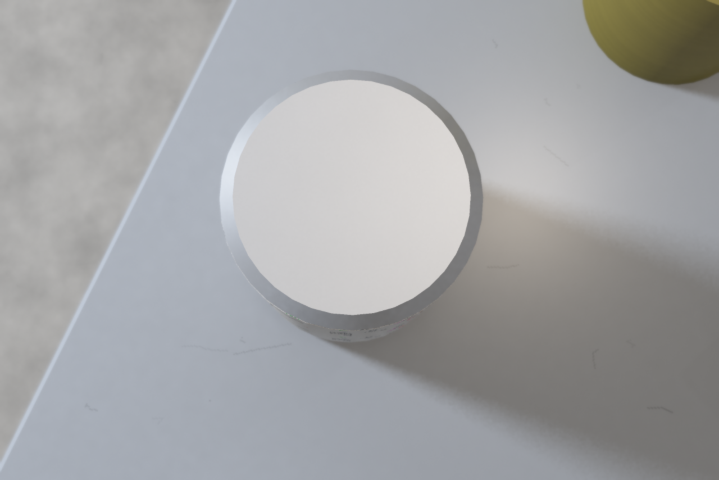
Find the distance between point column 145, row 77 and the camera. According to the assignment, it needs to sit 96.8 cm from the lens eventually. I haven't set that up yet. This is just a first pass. 132.2 cm
